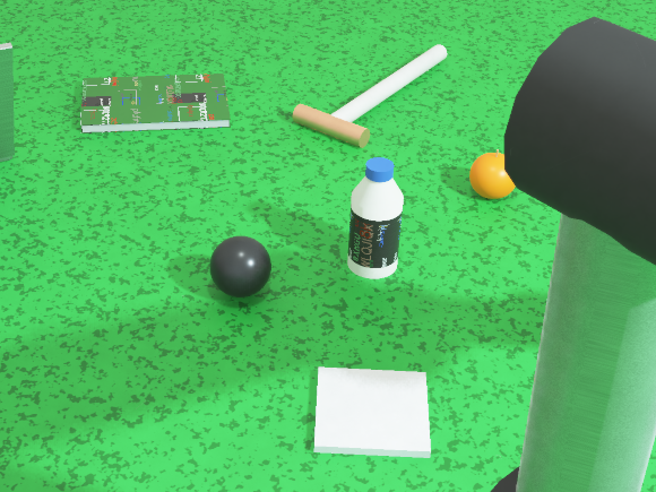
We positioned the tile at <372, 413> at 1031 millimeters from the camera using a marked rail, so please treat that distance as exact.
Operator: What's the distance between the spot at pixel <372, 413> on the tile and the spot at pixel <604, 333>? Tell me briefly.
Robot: I get 491 millimeters.
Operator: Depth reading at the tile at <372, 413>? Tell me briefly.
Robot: The camera is 1031 millimeters from the tile at <372, 413>.
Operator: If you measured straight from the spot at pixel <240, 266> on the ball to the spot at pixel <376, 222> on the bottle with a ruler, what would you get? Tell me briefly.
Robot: I get 155 millimeters.
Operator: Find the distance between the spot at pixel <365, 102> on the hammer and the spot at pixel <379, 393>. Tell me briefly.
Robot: I get 567 millimeters.
